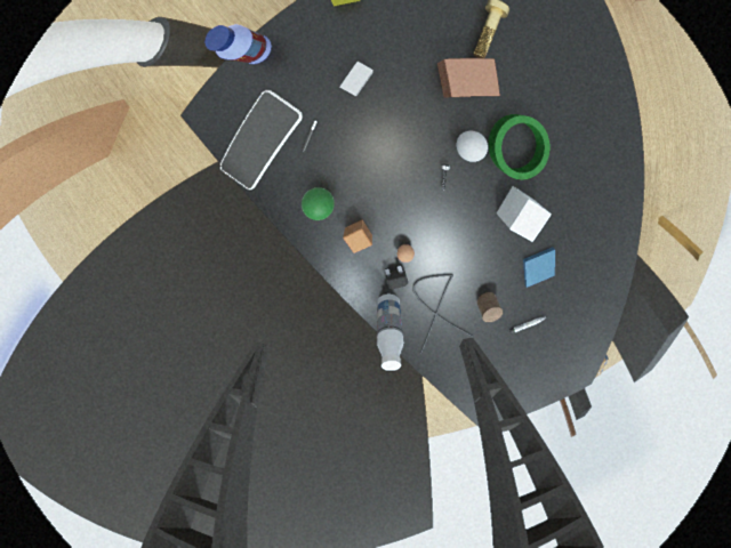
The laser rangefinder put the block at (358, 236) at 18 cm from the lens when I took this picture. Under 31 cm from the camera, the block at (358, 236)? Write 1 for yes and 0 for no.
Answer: 1
